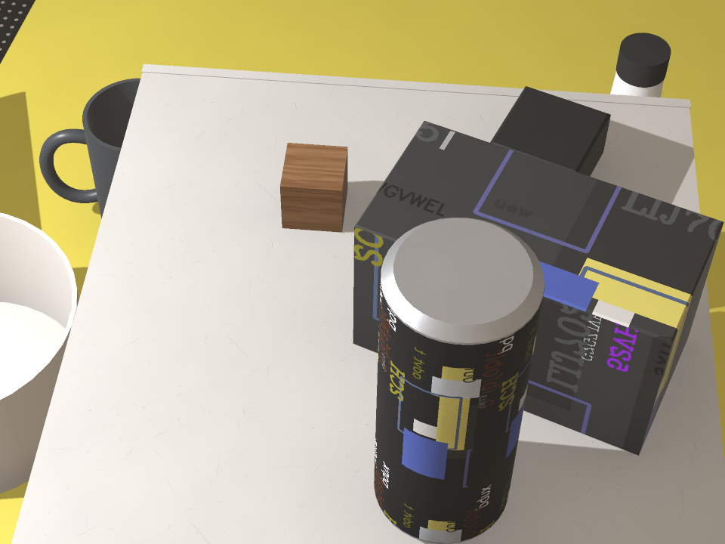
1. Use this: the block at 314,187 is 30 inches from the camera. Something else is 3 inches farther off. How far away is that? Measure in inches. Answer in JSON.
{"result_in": 33}
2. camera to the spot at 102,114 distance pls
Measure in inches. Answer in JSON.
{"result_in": 48.4}
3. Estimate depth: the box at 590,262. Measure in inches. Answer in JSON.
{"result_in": 25.6}
